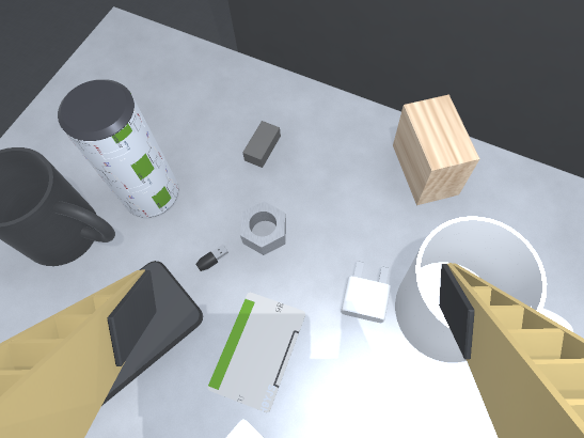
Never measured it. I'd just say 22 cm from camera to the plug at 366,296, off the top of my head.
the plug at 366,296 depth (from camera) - 40.5 cm
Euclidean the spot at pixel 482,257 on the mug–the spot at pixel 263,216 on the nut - 19.3 cm
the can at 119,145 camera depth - 35.7 cm
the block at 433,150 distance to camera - 40.3 cm
